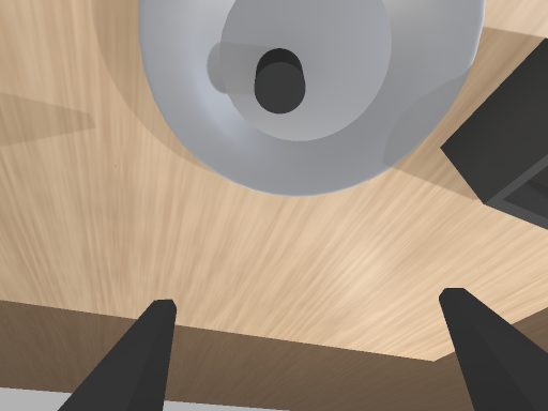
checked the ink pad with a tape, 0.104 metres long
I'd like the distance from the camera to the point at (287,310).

0.401 metres, roughly.

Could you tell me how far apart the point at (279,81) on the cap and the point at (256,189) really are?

Just about 0.085 metres.

